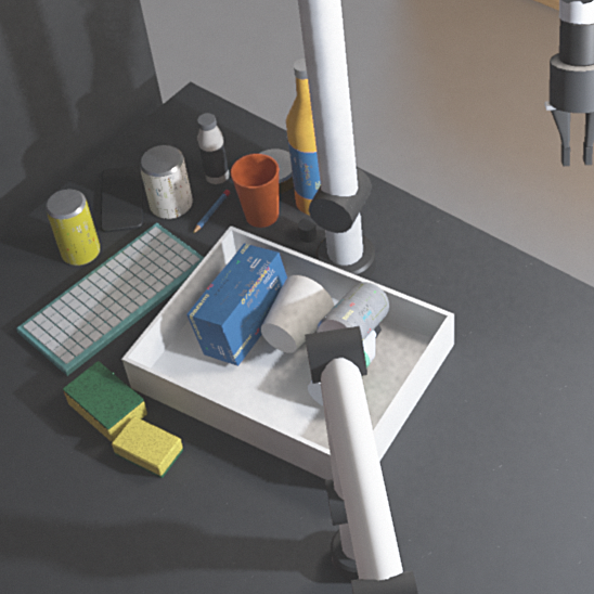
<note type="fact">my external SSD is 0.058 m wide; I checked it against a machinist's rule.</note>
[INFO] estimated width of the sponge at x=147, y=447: 0.06 m.
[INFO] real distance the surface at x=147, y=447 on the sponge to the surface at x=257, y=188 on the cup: 0.47 m.
